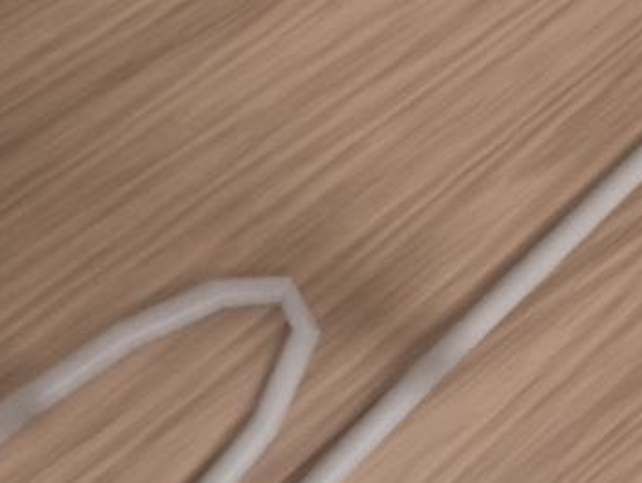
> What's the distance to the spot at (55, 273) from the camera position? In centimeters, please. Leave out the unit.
14.3
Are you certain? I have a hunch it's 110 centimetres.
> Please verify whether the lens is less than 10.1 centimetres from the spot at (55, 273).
no
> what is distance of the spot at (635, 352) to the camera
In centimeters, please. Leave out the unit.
15.3
